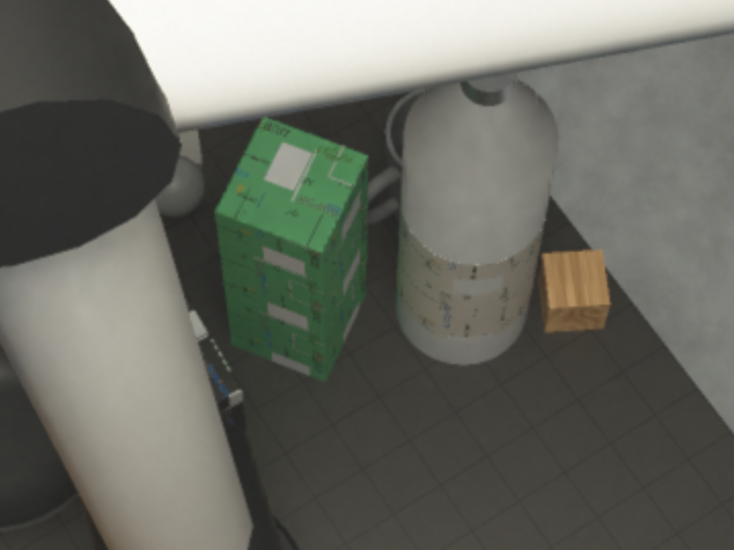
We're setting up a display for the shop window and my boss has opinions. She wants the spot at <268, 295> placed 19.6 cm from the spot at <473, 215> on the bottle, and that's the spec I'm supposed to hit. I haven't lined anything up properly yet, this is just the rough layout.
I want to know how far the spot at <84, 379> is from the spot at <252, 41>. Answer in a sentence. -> I get 22.6 cm.
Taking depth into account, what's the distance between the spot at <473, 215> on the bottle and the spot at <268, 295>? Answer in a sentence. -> My estimate is 16.4 cm.
